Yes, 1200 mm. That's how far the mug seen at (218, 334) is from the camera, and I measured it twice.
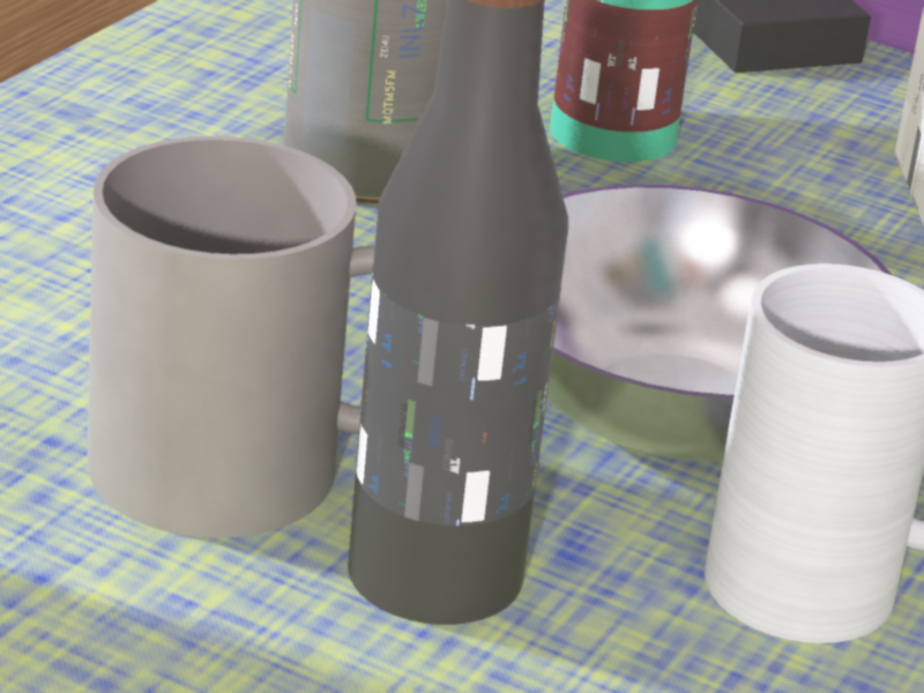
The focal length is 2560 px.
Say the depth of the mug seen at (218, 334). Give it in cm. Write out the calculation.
Distance = 120.0 cm (your figure)
No estimate is needed, so the answer is 120.0 cm.
